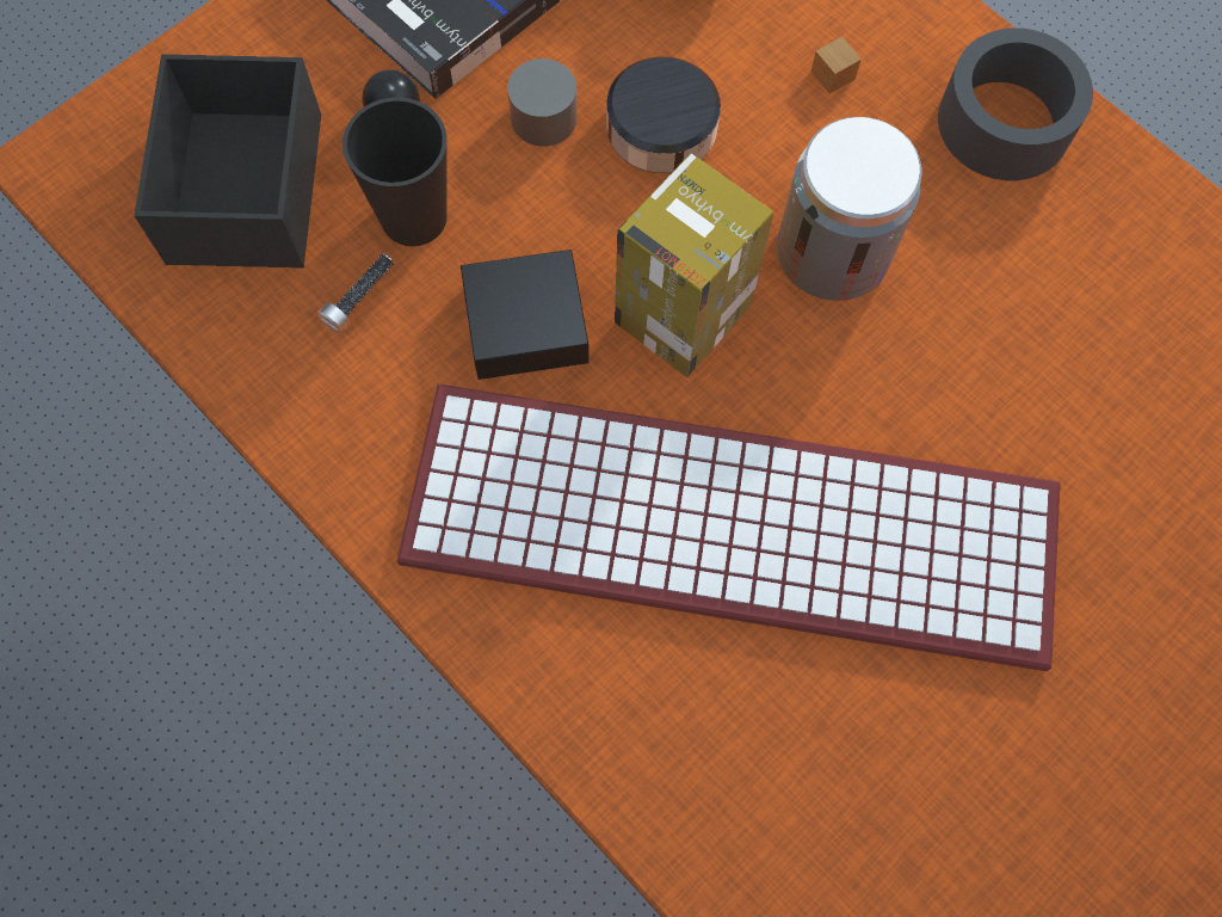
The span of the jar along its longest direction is 130 mm.
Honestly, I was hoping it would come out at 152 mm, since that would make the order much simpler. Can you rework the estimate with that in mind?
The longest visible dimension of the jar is 130 mm.
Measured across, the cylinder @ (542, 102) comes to 49 mm.
